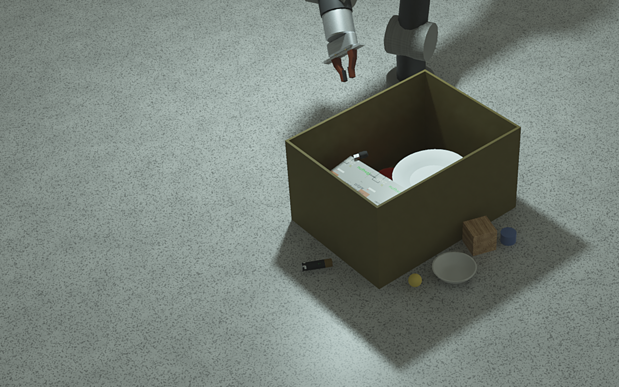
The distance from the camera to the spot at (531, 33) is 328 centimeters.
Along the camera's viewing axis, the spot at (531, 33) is 328 centimeters out.
